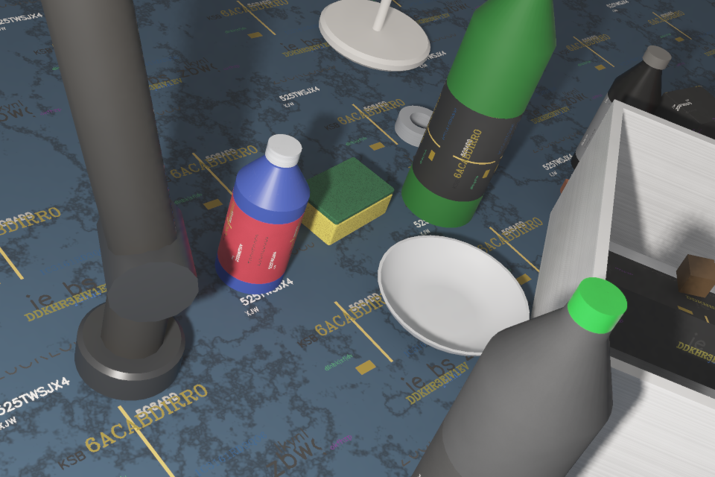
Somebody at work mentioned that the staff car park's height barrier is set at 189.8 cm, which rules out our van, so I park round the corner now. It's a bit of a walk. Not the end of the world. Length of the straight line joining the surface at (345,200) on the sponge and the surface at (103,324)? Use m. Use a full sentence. The Euclidean distance from the surface at (345,200) on the sponge to the surface at (103,324) measures 0.313 meters.
